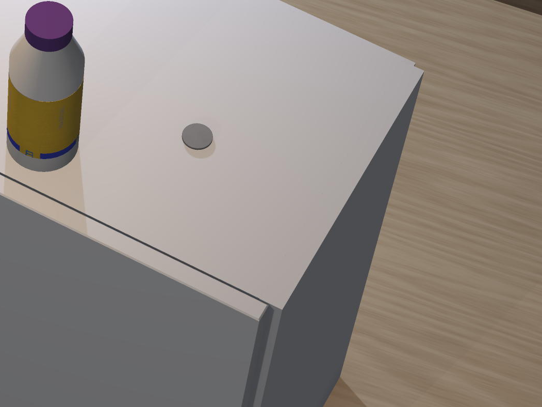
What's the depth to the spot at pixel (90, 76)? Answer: 1.58 m
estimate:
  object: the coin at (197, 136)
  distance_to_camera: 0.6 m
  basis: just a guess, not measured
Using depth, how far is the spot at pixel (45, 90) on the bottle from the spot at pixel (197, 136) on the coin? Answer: 0.14 m
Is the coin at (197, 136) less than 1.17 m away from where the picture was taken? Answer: no
